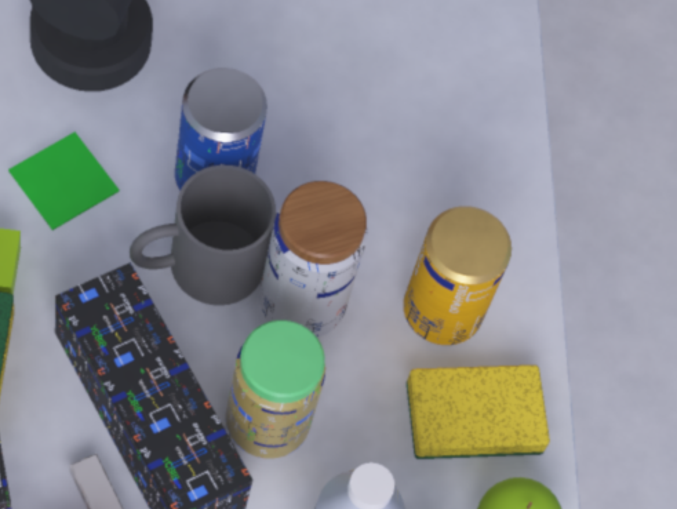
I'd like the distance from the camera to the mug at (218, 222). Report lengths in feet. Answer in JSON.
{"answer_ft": 5.5}
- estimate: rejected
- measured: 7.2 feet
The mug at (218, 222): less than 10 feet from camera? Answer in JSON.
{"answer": true}
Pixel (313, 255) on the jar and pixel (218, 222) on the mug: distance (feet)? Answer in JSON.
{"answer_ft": 0.8}
